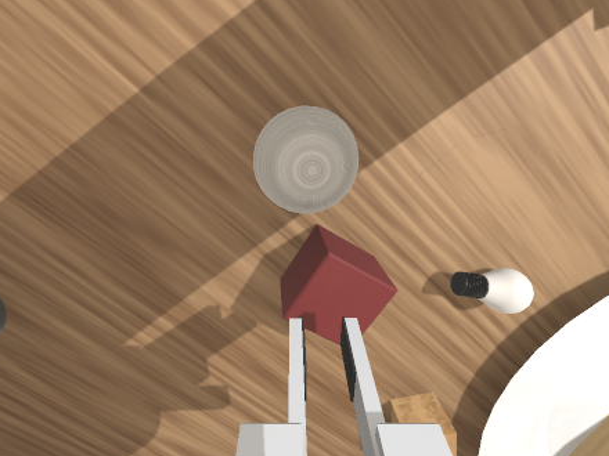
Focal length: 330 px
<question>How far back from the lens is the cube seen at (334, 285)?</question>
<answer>I'd say 5.1 in.</answer>
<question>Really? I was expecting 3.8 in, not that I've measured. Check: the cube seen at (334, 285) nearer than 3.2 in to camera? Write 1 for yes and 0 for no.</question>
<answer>0</answer>
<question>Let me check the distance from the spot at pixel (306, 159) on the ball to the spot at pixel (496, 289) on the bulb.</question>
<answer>They're about 4.5 in apart.</answer>
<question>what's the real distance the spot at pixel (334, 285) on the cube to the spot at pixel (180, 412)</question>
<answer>It's about 5.3 in.</answer>
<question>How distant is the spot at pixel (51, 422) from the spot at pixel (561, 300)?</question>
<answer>Somewhere around 11.6 in.</answer>
